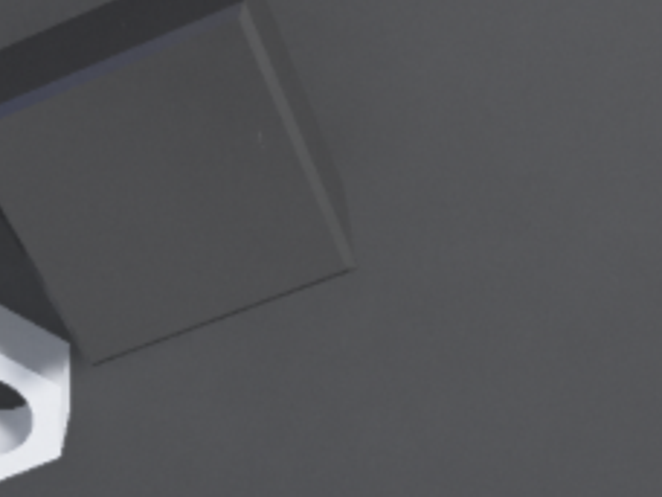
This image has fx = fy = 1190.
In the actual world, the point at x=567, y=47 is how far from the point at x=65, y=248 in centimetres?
8.3 centimeters
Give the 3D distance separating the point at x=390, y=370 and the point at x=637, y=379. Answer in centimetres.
4.5 centimeters
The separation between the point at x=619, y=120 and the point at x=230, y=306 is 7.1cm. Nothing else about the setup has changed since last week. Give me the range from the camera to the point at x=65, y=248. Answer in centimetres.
16.4 centimeters
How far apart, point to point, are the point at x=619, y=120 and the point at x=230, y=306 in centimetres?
7.1 centimeters
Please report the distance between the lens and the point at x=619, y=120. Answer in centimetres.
19.5 centimeters
